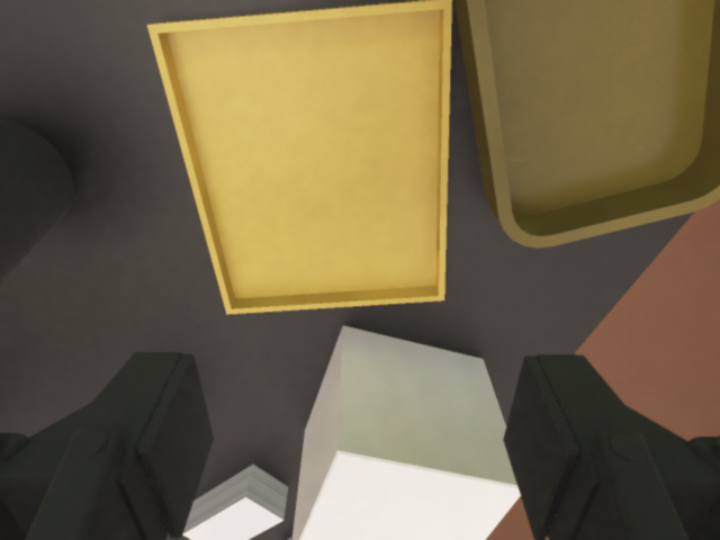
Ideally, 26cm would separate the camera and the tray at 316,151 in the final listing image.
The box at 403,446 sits 18.3cm from the camera.
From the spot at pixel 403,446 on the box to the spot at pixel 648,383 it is 157.6cm.
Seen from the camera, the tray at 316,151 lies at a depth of 18.7cm.
